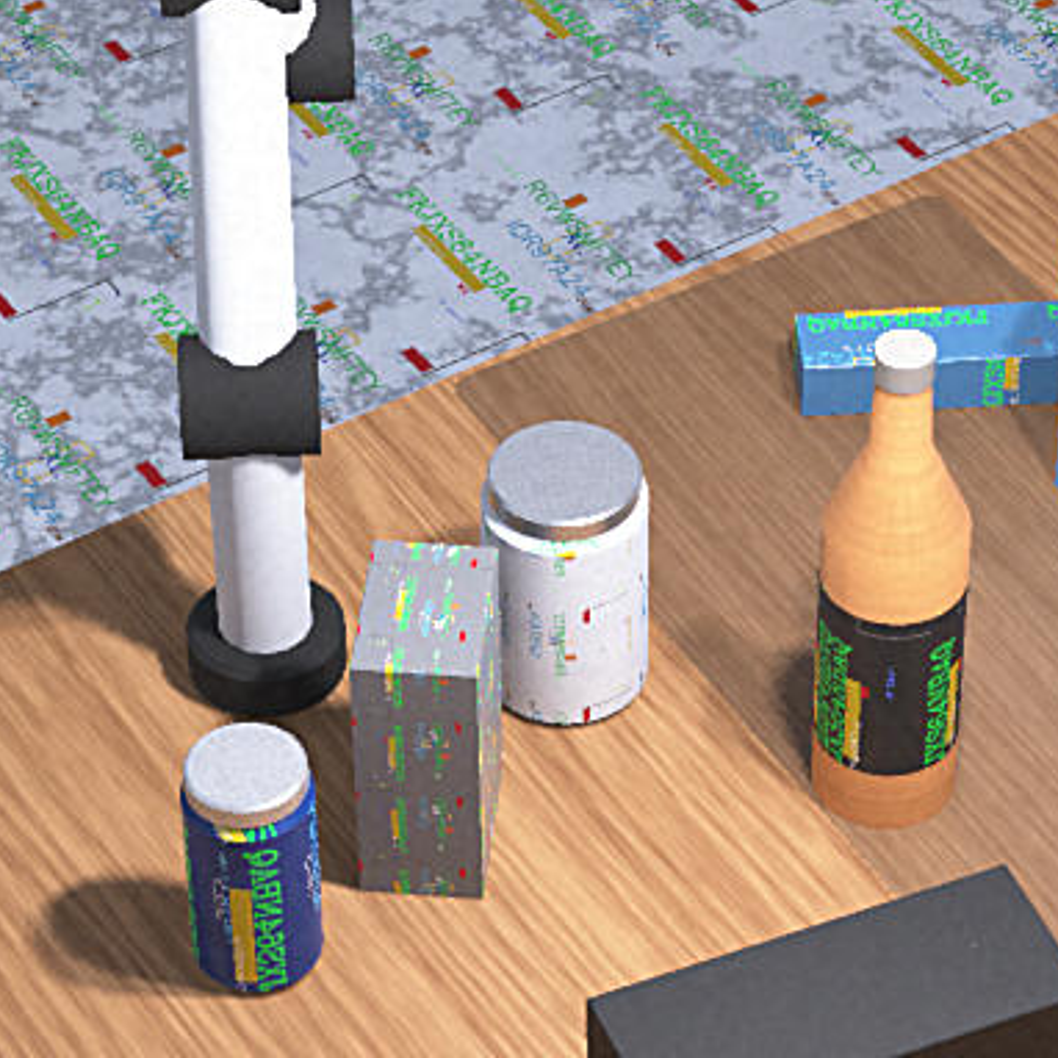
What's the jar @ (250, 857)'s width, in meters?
0.06 metres or so.

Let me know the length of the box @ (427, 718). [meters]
I'd say 0.19 metres.

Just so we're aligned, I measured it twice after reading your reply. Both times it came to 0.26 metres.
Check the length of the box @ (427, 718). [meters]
The answer is 0.26 metres.

